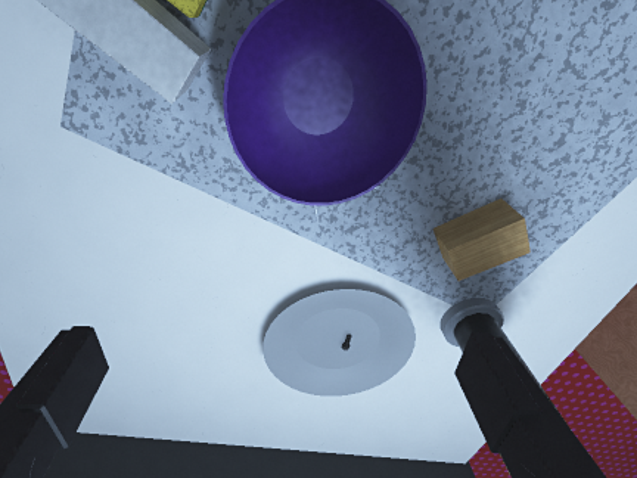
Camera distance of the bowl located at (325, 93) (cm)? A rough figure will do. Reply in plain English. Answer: The bowl located at (325, 93) has a depth from the camera of 40cm.
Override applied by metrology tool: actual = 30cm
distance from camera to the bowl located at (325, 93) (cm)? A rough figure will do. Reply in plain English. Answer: The bowl located at (325, 93) sits 30cm from the camera.
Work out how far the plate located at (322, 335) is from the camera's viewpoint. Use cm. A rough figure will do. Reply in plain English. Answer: The depth of the plate located at (322, 335) is 43cm.
